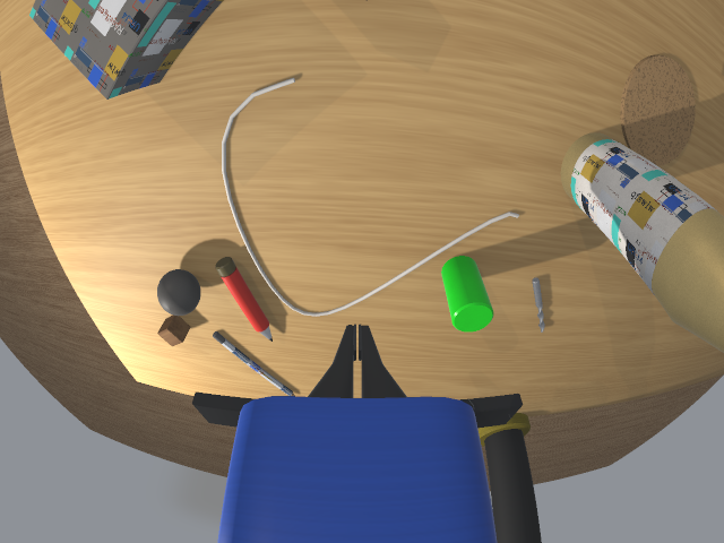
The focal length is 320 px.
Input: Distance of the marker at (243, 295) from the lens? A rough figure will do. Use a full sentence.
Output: Measured from the camera, the marker at (243, 295) is 0.25 metres away.
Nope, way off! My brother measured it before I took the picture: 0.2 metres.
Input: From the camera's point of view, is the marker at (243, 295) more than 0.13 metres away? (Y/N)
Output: Y
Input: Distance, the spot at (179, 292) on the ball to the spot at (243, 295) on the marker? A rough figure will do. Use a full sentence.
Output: The vector from the spot at (179, 292) on the ball to the spot at (243, 295) on the marker has a length of 0.04 metres.
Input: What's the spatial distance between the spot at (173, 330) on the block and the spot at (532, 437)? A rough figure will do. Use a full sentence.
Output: The spot at (173, 330) on the block and the spot at (532, 437) are 2.26 metres apart.
